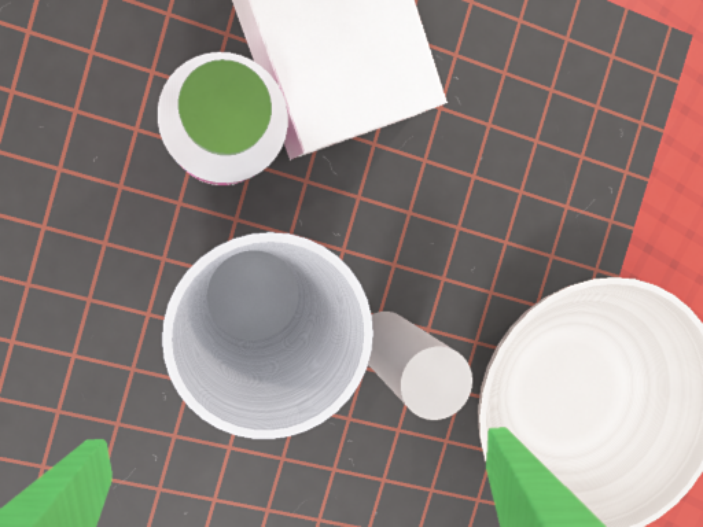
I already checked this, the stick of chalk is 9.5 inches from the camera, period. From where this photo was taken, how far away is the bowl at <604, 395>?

About 14.7 inches

